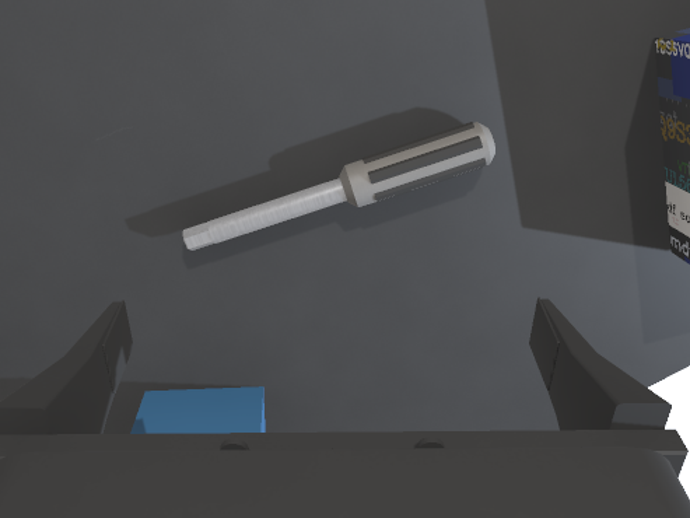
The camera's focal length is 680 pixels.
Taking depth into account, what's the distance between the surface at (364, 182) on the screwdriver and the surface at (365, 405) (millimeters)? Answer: 105
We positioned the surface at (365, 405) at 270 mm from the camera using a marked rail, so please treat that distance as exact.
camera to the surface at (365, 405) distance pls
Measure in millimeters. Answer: 270
